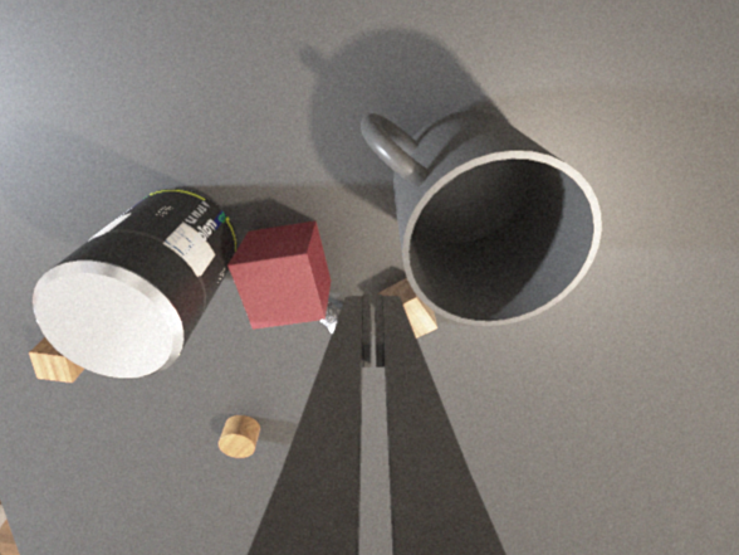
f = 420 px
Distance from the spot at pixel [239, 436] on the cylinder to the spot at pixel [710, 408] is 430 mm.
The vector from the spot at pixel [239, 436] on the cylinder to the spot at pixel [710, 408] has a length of 430 mm.
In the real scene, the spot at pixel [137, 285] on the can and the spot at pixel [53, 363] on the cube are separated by 204 mm, point to point.
